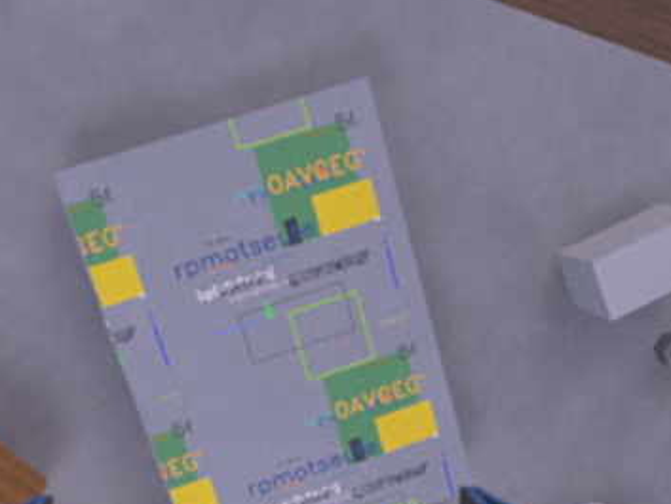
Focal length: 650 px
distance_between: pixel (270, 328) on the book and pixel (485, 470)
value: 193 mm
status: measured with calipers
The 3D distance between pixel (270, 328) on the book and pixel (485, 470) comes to 193 mm.
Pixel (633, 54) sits 429 mm from the camera.
